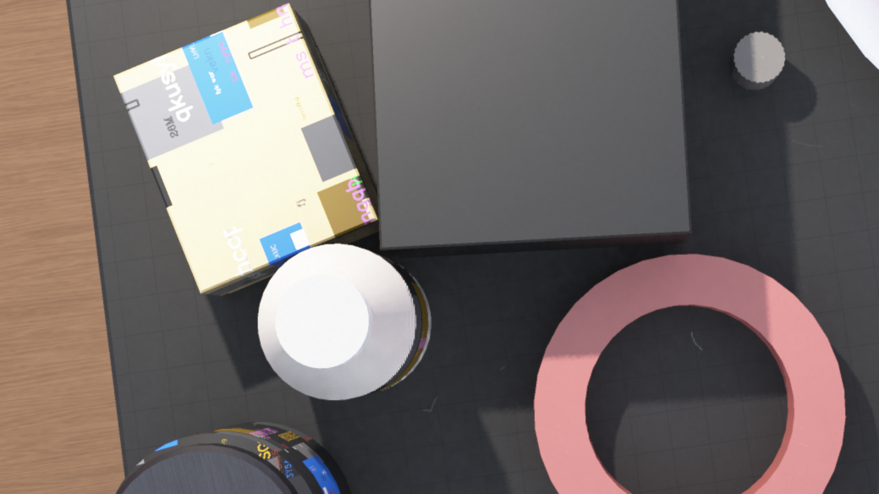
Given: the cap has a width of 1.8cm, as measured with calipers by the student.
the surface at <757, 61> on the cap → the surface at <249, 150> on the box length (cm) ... 18.4
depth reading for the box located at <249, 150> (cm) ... 72.2
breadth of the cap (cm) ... 1.8
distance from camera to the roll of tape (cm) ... 73.8
